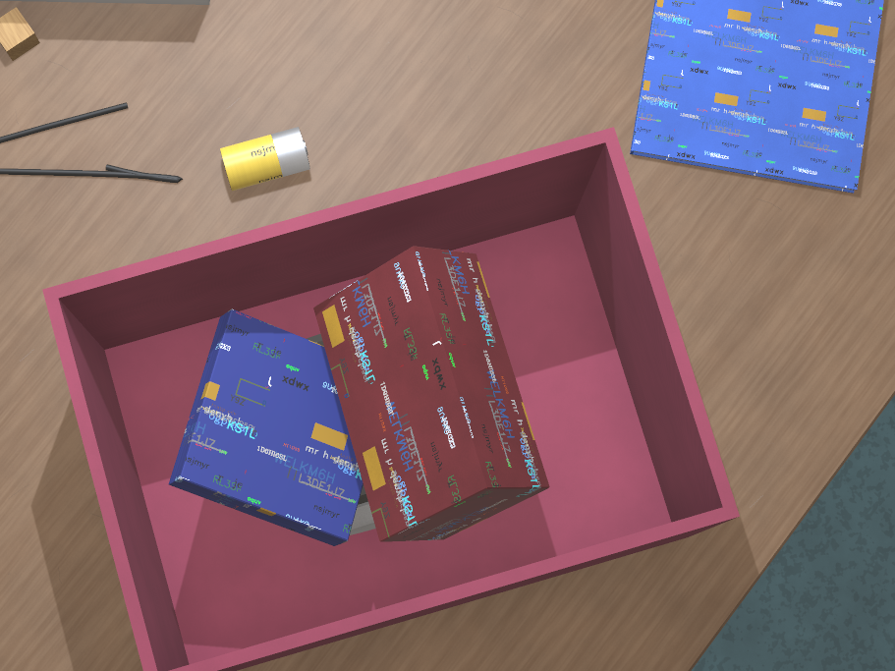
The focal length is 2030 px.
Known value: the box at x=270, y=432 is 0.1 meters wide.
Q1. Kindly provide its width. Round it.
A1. 0.1 meters.

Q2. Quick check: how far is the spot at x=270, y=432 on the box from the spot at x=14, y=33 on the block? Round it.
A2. 0.3 meters.

